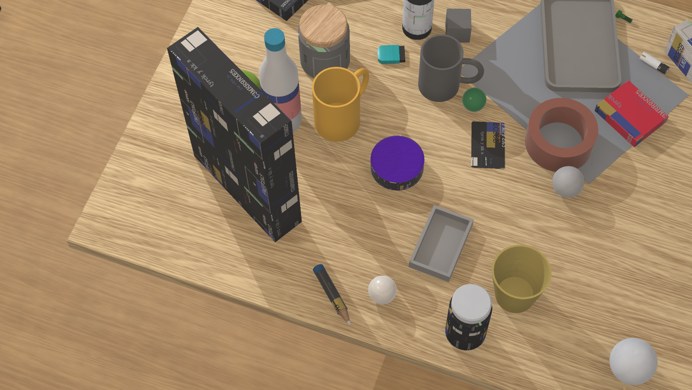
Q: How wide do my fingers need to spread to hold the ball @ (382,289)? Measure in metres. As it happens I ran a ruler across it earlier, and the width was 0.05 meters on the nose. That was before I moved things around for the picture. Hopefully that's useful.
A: The width of the ball @ (382,289) is 0.05 meters.
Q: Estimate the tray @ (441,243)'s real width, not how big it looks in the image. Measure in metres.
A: The width across the tray @ (441,243) works out to 0.08 meters.
